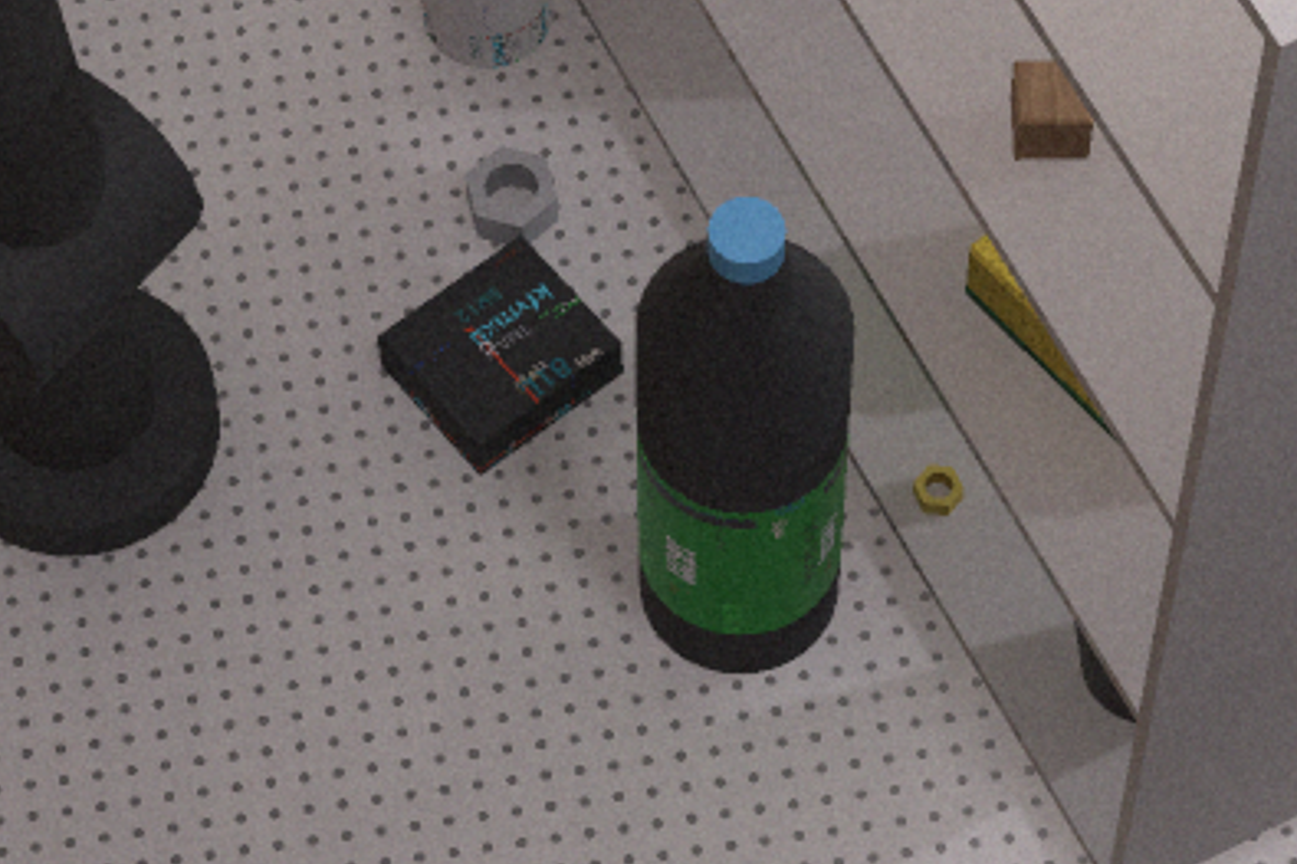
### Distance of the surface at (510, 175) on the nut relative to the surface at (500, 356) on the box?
11 cm.

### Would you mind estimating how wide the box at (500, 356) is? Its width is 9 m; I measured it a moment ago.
Roughly 9 cm. The 9 m figure must have the wrong number or unit.

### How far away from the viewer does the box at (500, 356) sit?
223 cm.

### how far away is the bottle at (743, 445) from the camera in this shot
199 cm.

